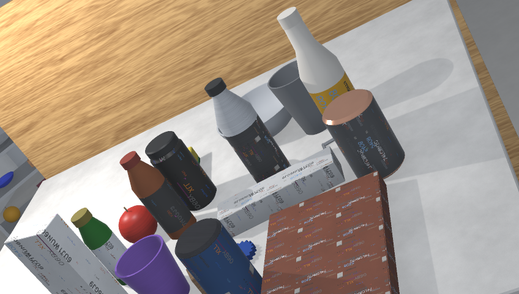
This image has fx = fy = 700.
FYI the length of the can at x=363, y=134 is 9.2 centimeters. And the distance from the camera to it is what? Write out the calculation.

Real size ≈ 9.2 cm (from the question)
Edges: (340, 95), (387, 177)
Apparent size = sqrt((387 - 340)^2 + (177 - 95)^2) = 95 px
Depth = focal length * real size / apparent size = 700 * 9.2 / 95 = 67.8 cm
